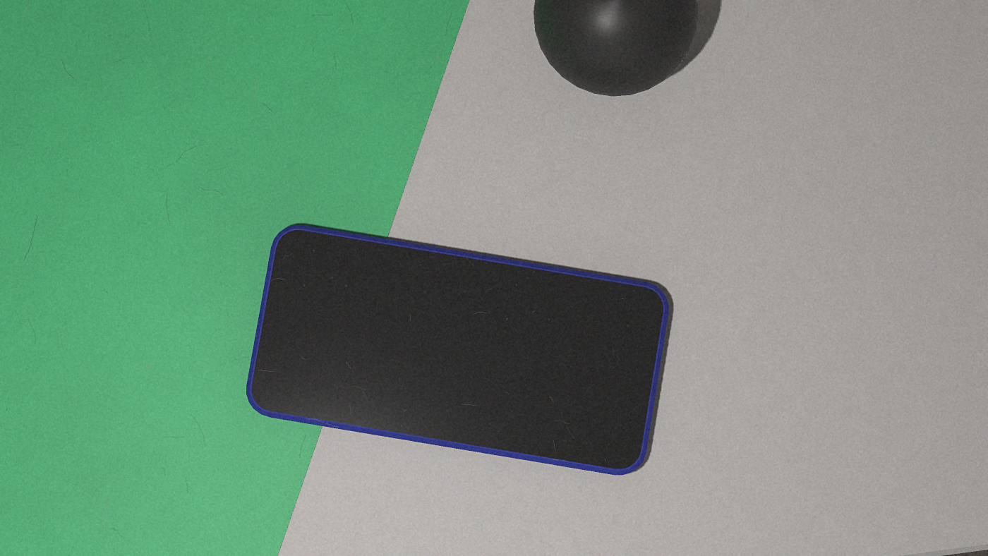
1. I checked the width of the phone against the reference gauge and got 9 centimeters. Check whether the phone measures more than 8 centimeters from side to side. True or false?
true
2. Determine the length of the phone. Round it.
19 centimeters.
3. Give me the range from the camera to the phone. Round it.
The depth is 108 centimeters.
